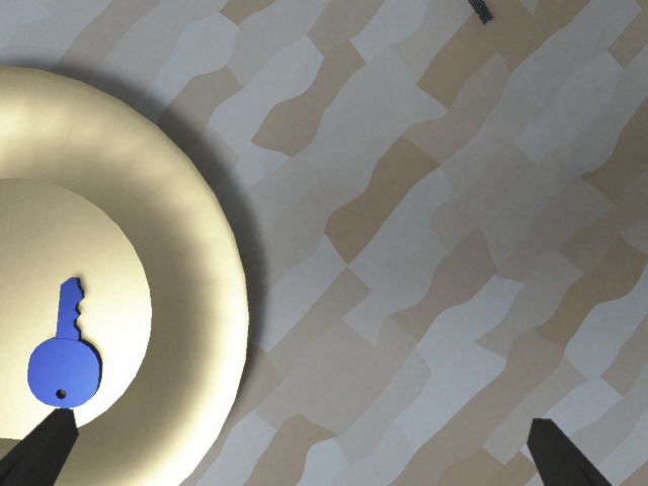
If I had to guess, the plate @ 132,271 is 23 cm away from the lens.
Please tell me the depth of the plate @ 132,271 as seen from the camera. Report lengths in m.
The camera depth at the plate @ 132,271 is 0.197 metres.
